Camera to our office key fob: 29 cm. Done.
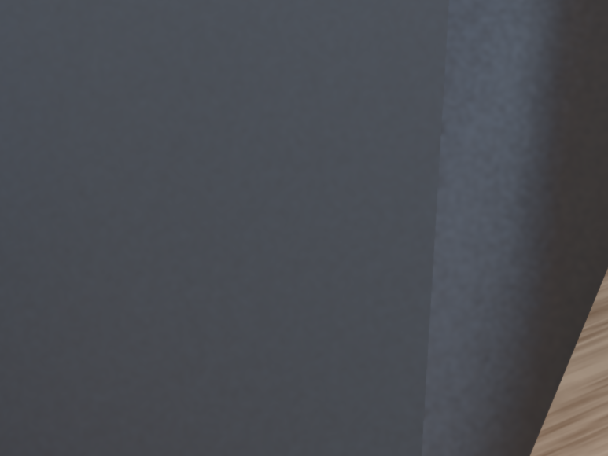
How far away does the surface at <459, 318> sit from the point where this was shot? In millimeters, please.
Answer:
487 millimetres
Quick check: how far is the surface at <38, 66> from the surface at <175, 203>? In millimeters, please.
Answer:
33 millimetres
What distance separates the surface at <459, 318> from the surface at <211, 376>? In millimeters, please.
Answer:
48 millimetres
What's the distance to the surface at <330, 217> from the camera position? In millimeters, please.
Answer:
455 millimetres
